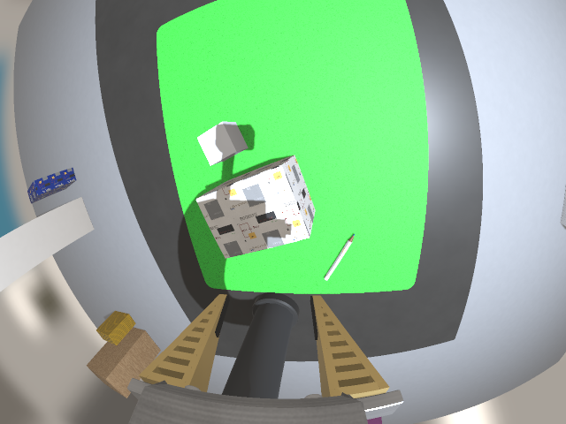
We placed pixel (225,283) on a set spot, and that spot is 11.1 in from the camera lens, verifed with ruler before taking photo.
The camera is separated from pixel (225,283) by 11.1 in.
